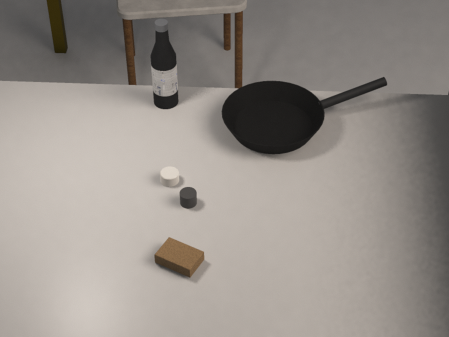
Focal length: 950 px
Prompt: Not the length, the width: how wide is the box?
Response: roughly 0.06 meters

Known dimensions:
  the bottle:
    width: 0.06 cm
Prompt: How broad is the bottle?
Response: About 0.06 meters, going by the photo. Is 0.06 cm a typo?

